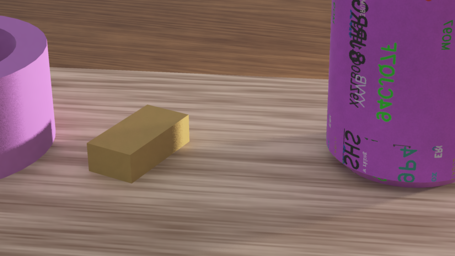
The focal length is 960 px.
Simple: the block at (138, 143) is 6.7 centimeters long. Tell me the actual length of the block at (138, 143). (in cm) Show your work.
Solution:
Physical span = 6.7 cm (your figure)
Answer: 6.7 cm
